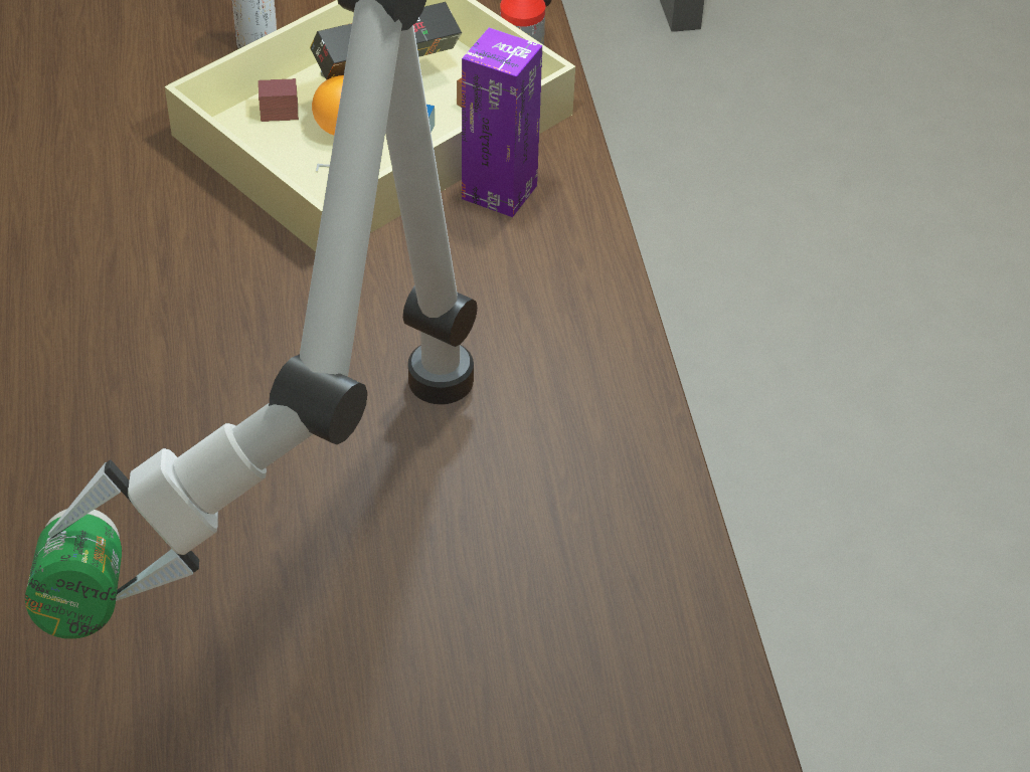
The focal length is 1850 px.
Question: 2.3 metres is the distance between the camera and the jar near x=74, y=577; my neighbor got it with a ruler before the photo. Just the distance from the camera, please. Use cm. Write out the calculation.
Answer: Depth = 230.0 cm (as stated)
So the depth is 230.0 cm.
